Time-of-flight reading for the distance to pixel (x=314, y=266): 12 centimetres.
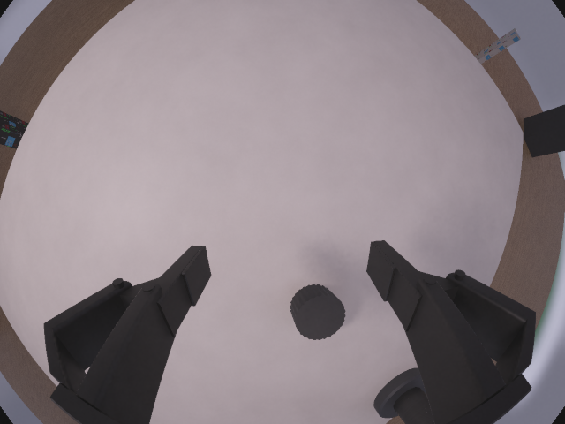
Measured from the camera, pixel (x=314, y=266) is 12 centimetres away.
